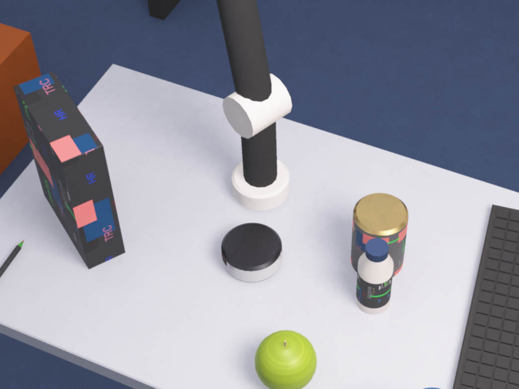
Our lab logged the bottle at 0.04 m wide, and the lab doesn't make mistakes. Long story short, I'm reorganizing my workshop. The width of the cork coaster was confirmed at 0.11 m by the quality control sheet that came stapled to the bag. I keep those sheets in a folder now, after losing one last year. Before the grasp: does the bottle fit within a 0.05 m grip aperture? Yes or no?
Yes
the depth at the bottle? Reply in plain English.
The camera is 1.21 m from the bottle.
